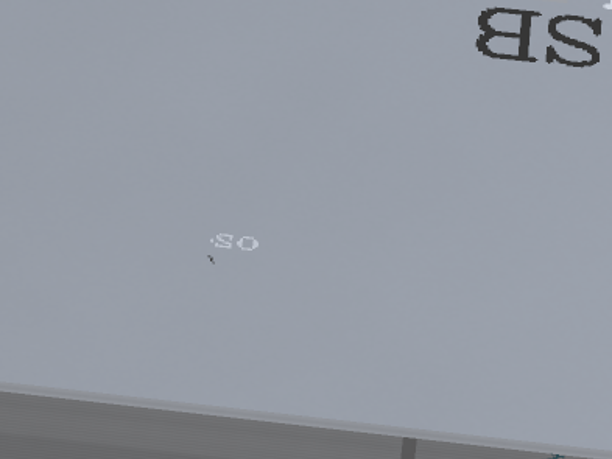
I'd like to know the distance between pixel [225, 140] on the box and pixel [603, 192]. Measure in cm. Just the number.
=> 4.8
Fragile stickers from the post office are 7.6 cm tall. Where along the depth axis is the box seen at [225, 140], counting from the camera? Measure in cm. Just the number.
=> 49.4
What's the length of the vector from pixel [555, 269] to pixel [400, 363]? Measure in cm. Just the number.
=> 2.5
